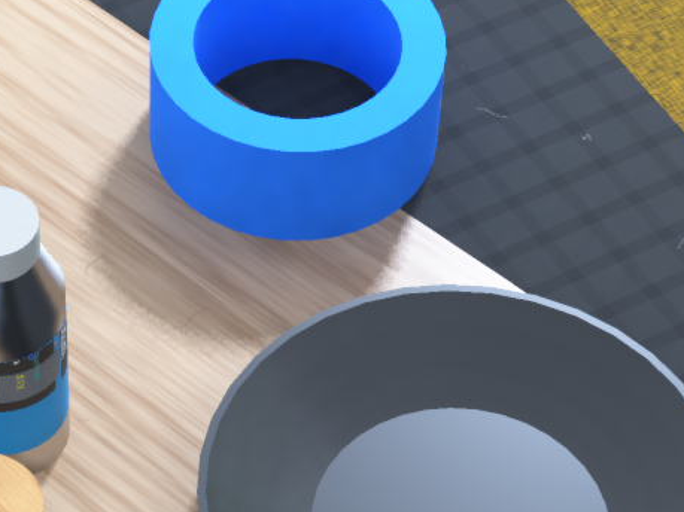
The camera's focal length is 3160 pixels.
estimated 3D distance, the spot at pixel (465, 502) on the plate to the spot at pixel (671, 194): 7 inches
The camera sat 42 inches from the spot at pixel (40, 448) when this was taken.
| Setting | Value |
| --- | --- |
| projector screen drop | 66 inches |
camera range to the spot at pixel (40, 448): 42 inches
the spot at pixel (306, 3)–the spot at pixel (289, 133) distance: 3 inches
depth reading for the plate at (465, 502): 42 inches
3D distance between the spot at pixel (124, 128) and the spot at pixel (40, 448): 6 inches
